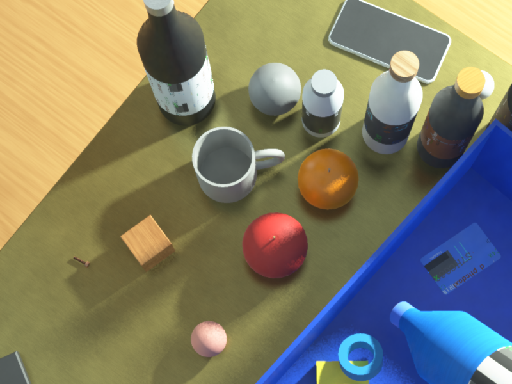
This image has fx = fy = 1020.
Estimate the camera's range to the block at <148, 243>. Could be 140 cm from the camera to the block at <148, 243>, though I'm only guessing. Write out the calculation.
Physical span ≈ 4.4 cm
Edge pixels: (133, 254), (163, 232)
Span in pixels = √((163 - 133)² + (254 - 232)²) = 37 px
Distance = focal length · physical span / span in pixels = 1020 · 4.4 / 37 = 121.3 cm
